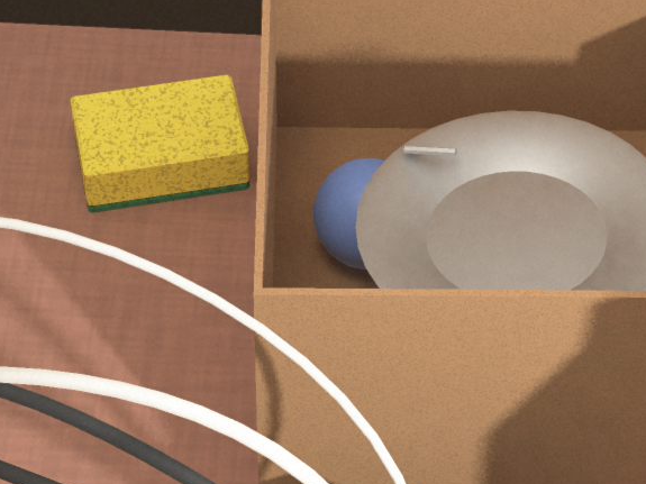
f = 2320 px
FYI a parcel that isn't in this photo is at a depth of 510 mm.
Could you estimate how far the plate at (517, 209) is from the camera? 1335 mm
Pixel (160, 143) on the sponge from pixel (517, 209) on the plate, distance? 231 mm
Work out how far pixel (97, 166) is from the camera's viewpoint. 1407 mm
